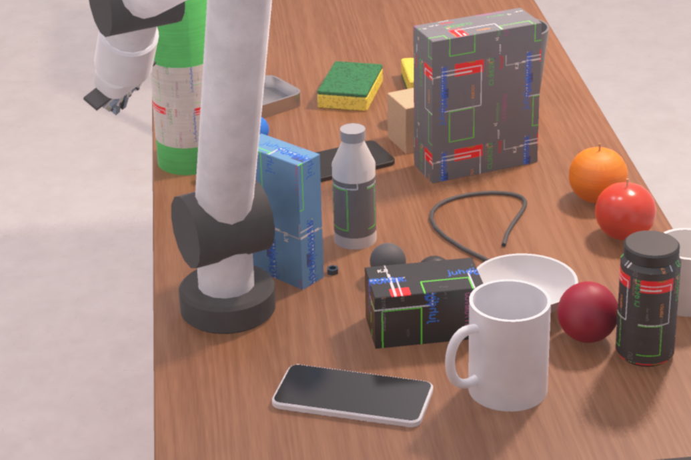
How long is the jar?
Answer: ~0.15 m
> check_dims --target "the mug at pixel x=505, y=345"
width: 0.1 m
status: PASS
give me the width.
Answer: 0.1 m
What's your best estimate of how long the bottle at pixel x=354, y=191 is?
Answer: ~0.15 m
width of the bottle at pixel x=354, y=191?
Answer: ~0.05 m
